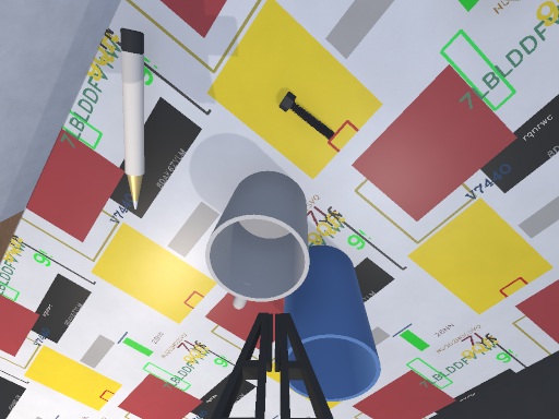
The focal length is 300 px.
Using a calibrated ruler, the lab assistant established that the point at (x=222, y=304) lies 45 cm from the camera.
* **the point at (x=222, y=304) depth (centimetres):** 45
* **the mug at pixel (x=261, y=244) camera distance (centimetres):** 37
